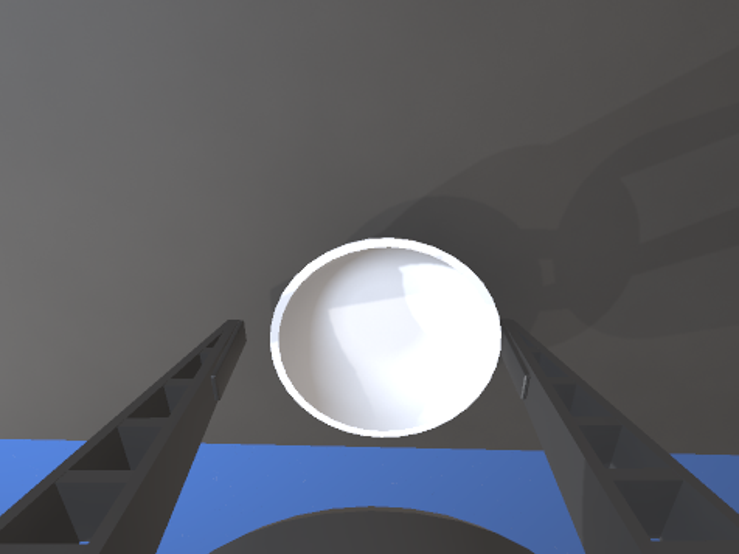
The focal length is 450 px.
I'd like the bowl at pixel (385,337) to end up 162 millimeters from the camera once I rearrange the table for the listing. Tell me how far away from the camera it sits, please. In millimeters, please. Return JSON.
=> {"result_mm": 184}
